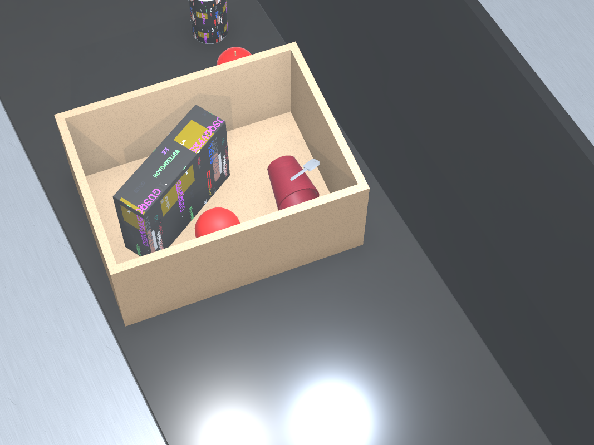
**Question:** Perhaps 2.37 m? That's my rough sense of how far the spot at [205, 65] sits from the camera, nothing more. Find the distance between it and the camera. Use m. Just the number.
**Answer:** 2

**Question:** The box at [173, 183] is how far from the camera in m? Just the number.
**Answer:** 1.69

